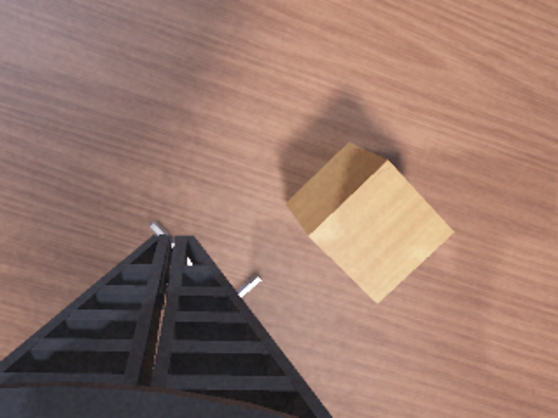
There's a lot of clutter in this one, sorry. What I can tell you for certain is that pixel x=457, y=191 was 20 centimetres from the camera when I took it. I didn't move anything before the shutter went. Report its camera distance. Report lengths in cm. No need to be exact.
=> 20 centimetres
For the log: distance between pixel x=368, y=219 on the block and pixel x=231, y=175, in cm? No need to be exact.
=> ~6 centimetres
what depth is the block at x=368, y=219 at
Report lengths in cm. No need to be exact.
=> ~15 centimetres
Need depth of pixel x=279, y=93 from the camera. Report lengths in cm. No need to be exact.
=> ~17 centimetres
